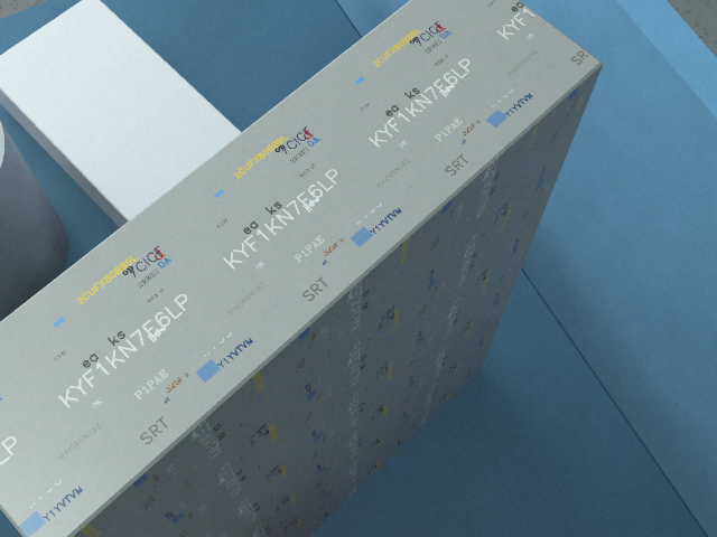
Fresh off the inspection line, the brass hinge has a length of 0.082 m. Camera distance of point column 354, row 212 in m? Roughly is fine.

Approximately 0.25 m.

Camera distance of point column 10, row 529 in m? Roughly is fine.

About 0.48 m from the camera.

